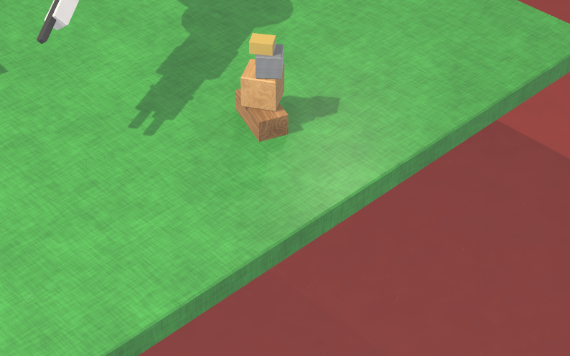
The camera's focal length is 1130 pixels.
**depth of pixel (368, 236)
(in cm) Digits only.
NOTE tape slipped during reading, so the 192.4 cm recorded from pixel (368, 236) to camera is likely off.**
231.1

